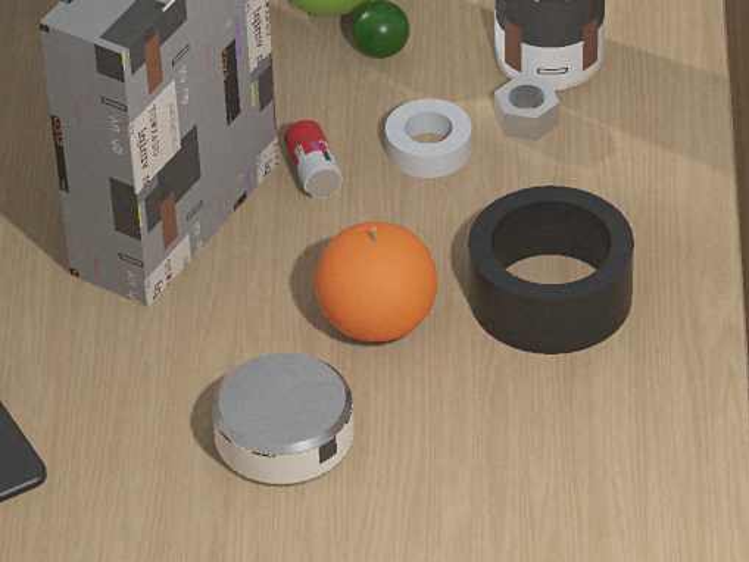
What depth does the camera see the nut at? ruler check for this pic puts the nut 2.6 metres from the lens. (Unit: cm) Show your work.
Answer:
Depth = 260.0 cm (given)
So the depth is 260.0 cm.
